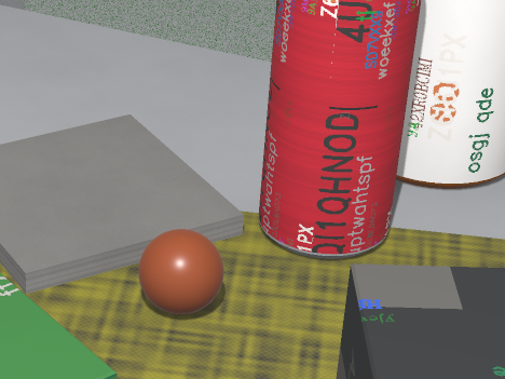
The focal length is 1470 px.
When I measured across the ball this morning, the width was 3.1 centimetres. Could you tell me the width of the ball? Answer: 3.1 centimetres
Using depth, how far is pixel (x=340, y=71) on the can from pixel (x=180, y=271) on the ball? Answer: about 9.4 centimetres
